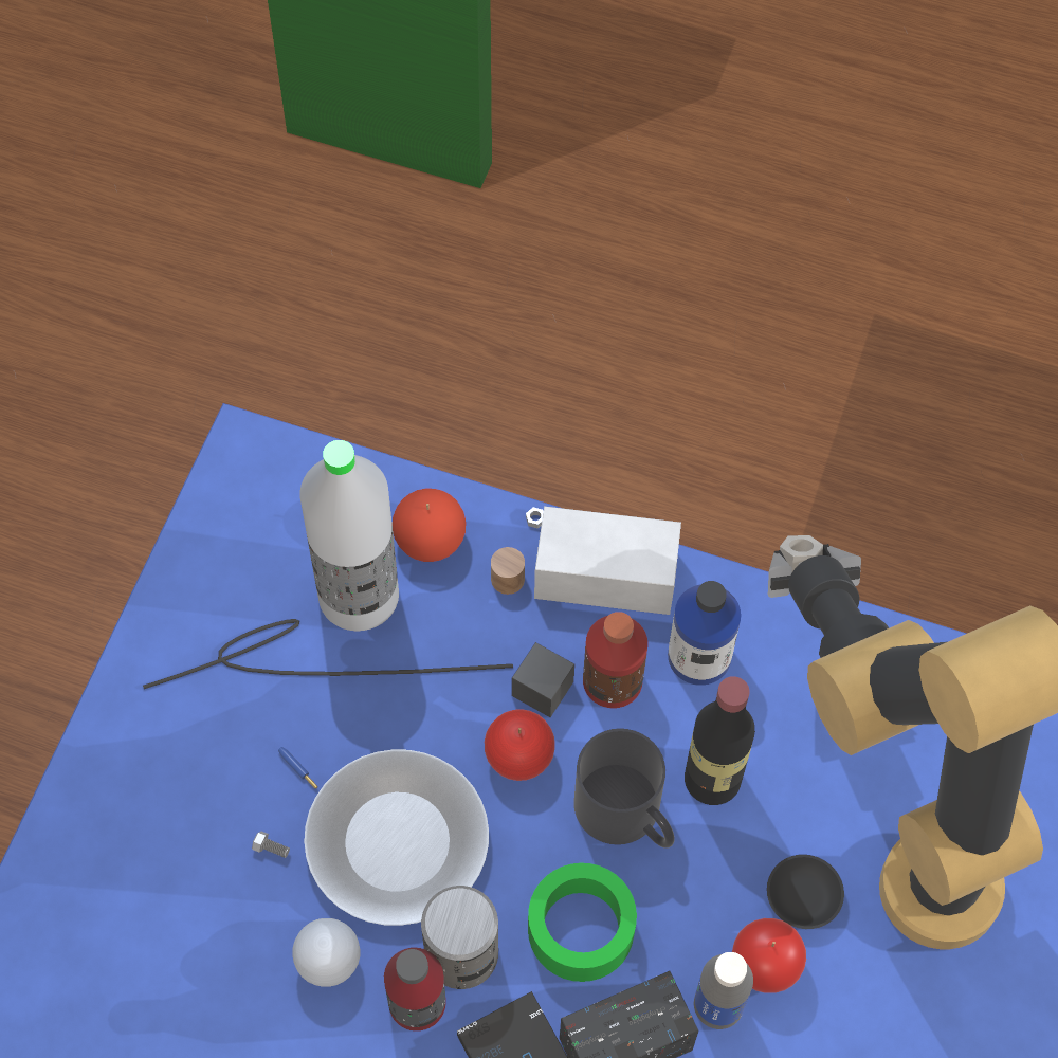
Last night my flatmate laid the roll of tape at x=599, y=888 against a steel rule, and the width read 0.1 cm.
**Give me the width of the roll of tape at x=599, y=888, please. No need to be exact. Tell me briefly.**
I think there's been a mix-up: it looks like 0.1 m, not 0.1 cm.

